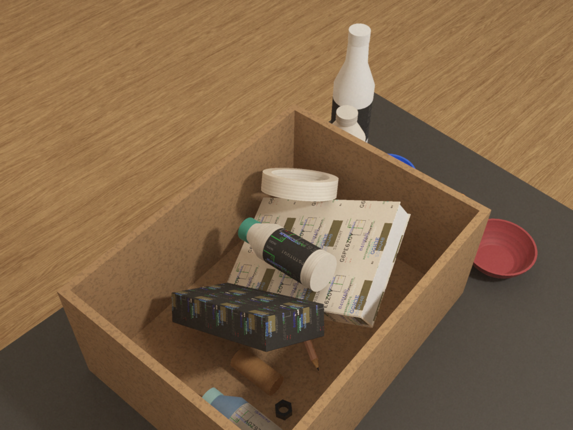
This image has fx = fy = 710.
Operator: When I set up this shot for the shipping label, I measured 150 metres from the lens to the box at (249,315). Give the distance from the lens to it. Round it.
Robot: I think there's been a mix-up: it looks like 0.76 metres, not 150 metres.
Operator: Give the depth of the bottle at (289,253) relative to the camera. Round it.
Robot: 0.81 metres.
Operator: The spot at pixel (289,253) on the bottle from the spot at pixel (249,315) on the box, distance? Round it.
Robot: 0.1 metres.
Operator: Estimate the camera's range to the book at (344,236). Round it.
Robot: 0.85 metres.
